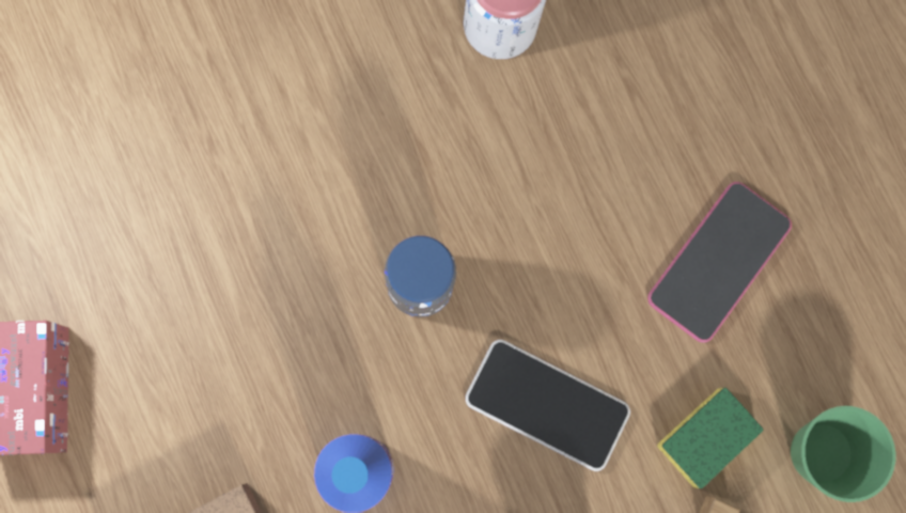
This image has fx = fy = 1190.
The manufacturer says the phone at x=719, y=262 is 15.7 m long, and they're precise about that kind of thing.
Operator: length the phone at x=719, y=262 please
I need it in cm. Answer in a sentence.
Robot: I think there's been a mix-up: it looks like 15.7 cm, not 15.7 m.
